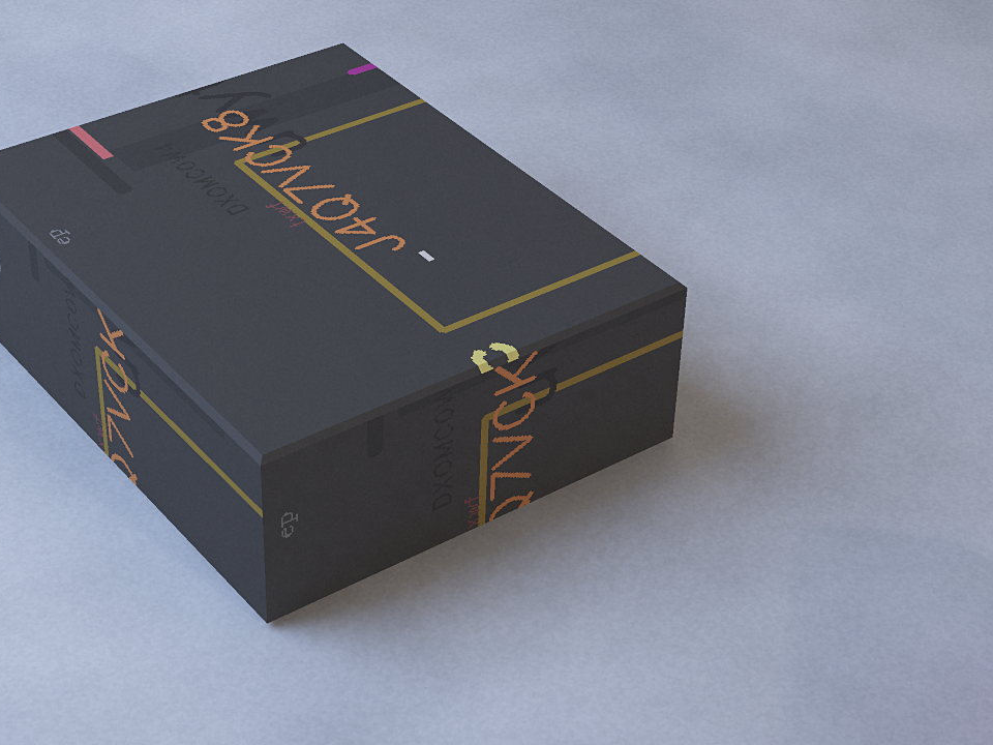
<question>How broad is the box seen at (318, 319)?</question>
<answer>About 75 millimetres across.</answer>
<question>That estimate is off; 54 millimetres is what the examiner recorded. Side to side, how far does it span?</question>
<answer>54 millimetres</answer>
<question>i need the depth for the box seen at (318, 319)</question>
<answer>It's 208 millimetres away.</answer>
